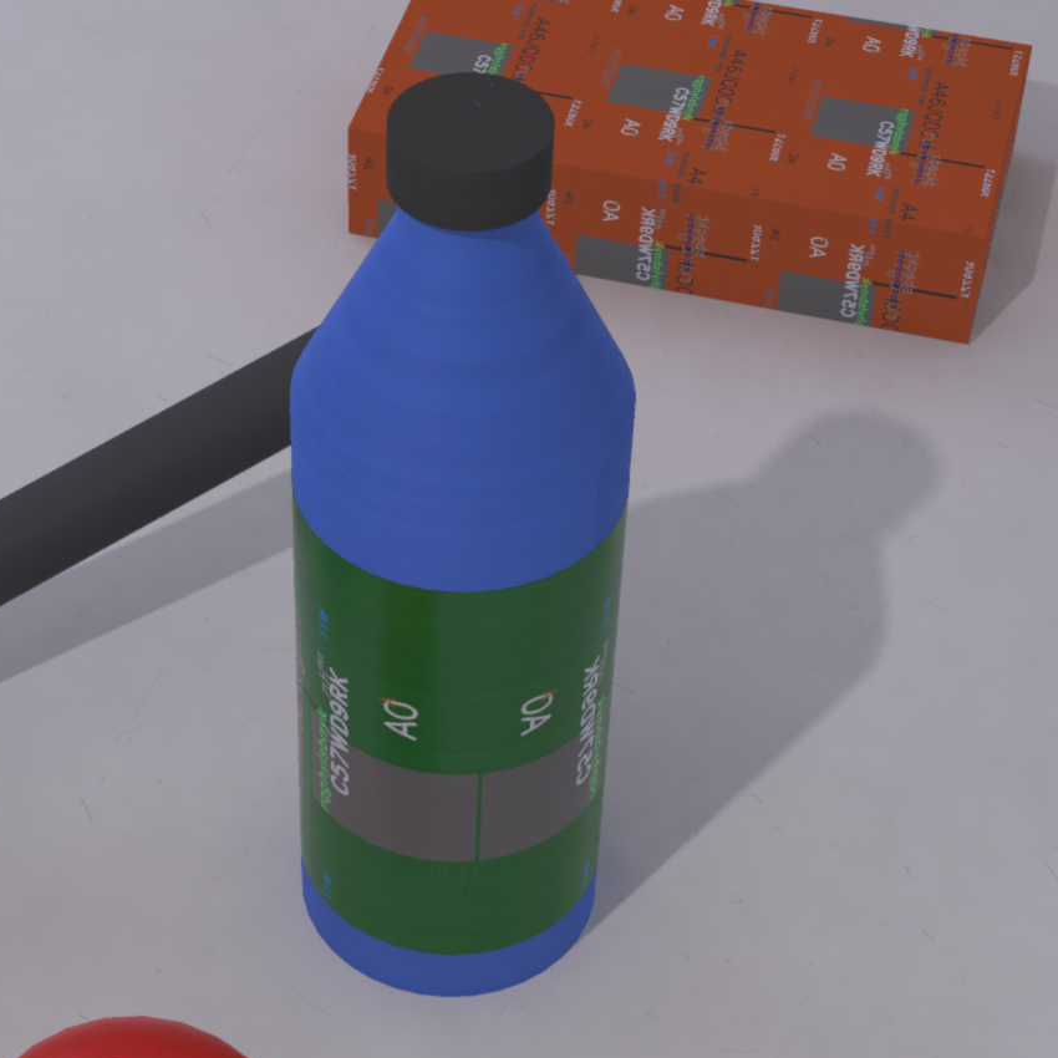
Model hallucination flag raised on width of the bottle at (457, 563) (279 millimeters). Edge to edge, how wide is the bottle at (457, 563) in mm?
The bottle at (457, 563): about 65 millimeters.
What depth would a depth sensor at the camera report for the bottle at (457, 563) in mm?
Approximately 565 millimeters.
